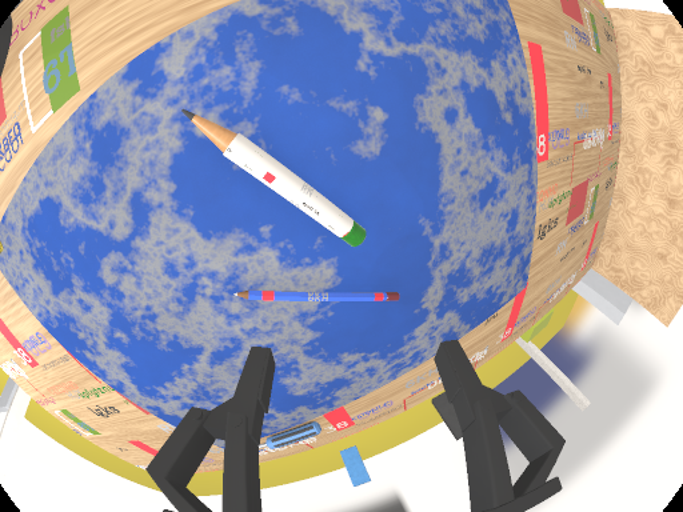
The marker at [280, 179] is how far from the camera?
12.1 centimeters
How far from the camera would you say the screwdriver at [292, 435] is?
25.7 centimeters
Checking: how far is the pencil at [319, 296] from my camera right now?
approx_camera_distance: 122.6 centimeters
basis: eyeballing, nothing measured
17.3 centimeters
